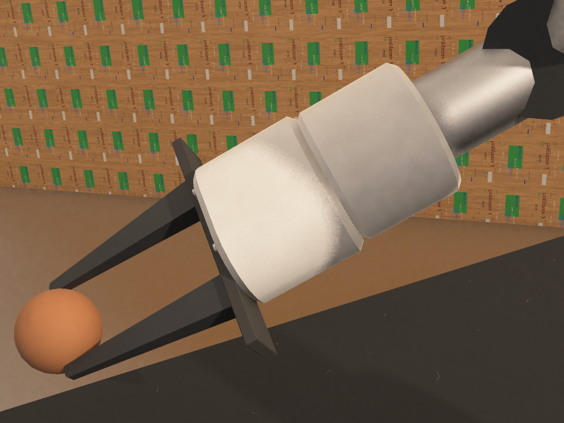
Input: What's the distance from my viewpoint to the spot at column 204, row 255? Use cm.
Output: It's roughly 259.8 centimeters from the lens.
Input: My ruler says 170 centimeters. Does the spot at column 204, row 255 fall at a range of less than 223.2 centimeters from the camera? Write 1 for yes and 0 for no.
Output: 1
